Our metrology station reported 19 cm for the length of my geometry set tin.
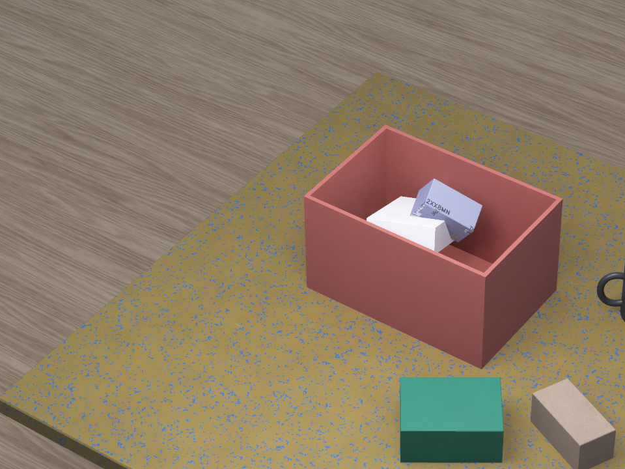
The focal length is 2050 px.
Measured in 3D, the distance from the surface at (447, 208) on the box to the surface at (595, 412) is 37 cm.
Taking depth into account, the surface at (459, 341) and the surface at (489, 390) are 13 cm apart.
